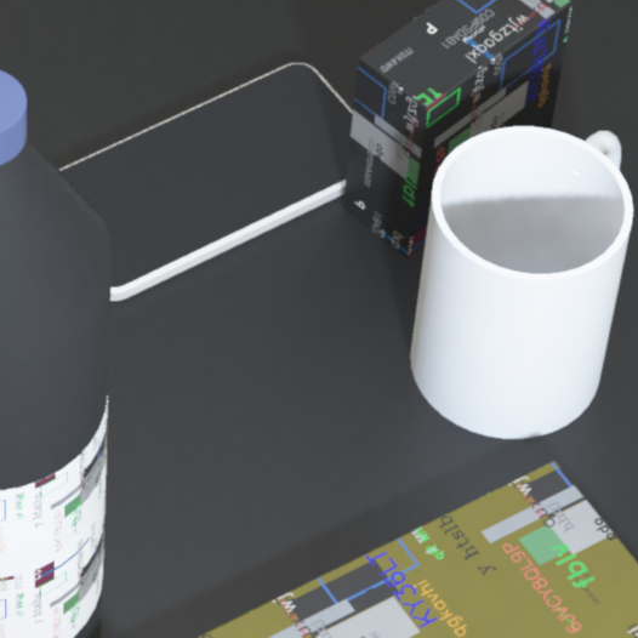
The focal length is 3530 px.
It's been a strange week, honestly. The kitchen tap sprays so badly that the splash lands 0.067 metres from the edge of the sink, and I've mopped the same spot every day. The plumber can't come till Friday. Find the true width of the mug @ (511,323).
around 0.08 metres

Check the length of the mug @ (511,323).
around 0.13 metres

